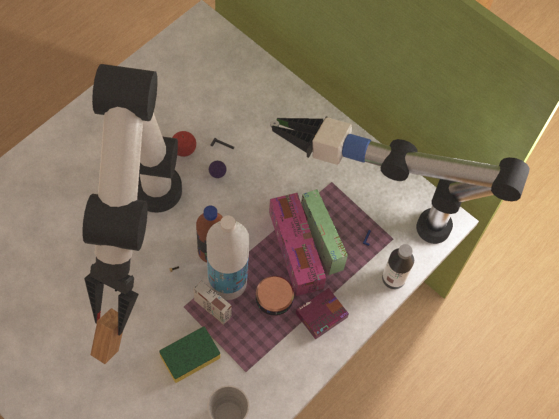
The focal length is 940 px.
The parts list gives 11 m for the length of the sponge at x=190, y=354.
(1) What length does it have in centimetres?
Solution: 11 m can't be right. It looks like about 11cm.
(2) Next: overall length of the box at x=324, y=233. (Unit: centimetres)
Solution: 19cm
